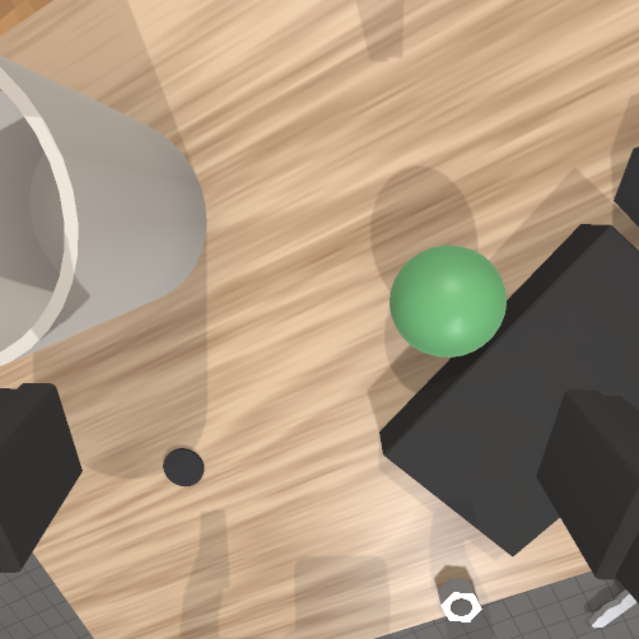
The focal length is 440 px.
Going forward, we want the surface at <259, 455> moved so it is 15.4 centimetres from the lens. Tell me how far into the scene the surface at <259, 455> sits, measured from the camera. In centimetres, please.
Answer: The surface at <259, 455> is at a depth of 20 cm.
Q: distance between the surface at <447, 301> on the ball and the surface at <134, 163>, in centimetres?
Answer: A straight line from the surface at <447, 301> on the ball to the surface at <134, 163> would be 10 cm long.
